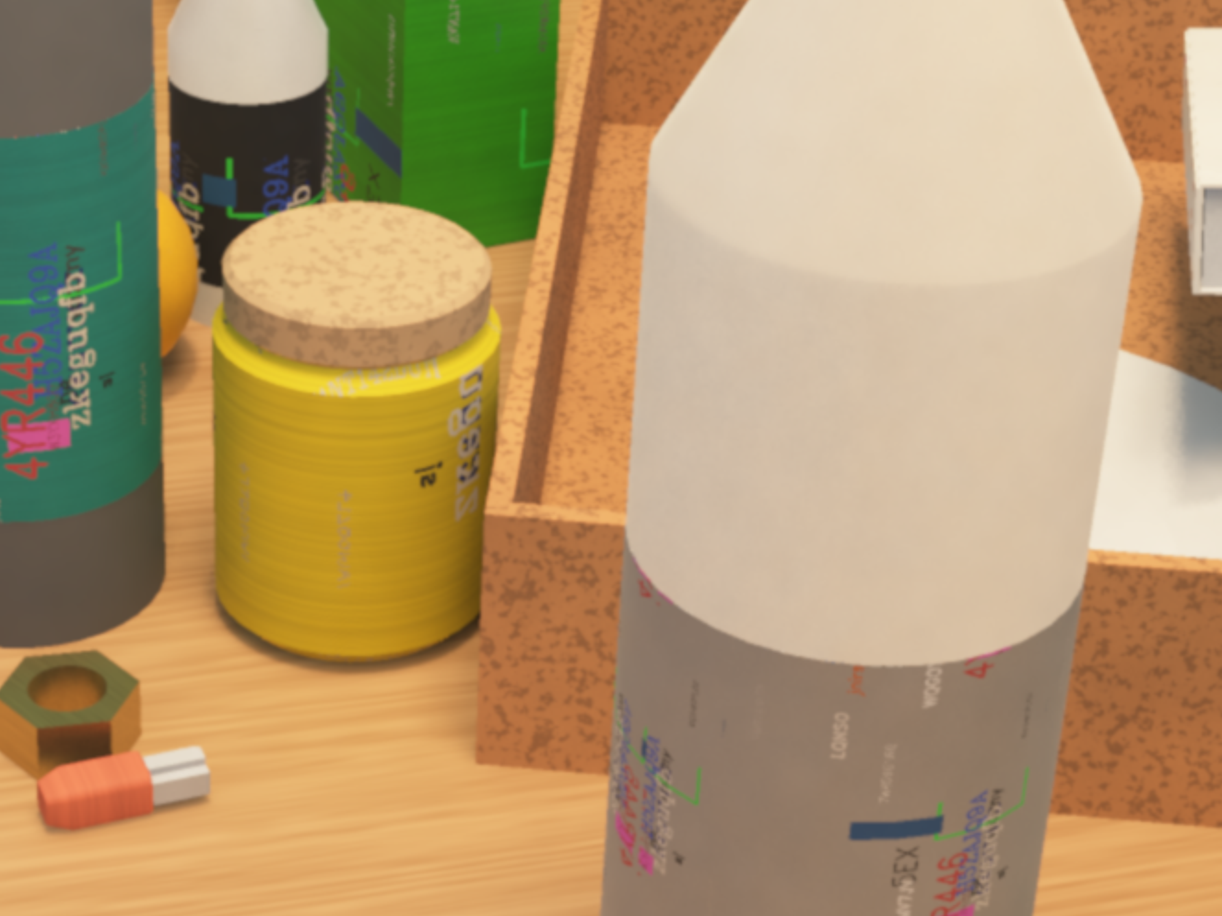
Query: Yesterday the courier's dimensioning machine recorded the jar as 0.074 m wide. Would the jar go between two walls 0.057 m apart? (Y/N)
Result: N
